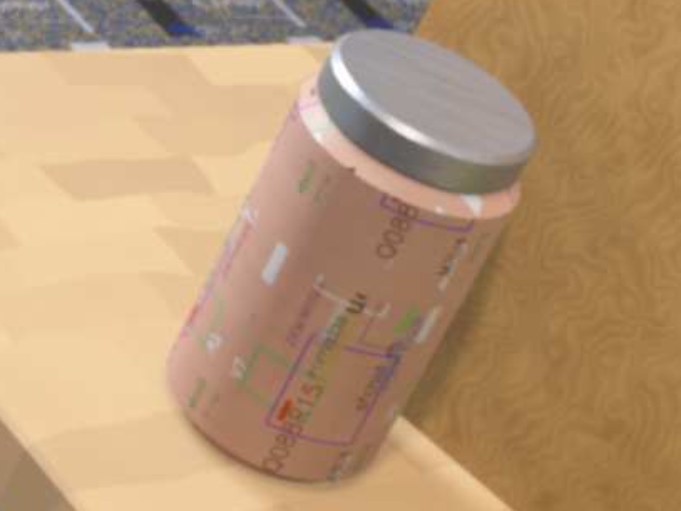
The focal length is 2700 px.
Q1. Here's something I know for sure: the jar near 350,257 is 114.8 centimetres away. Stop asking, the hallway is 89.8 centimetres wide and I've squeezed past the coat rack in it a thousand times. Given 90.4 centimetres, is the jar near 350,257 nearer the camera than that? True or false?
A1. False.

